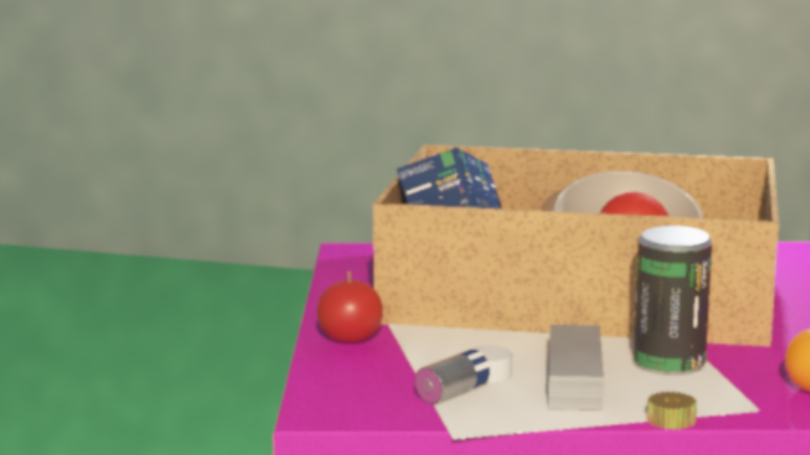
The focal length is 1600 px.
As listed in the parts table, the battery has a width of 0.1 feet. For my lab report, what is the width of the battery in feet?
0.1 feet
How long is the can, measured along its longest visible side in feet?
0.4 feet
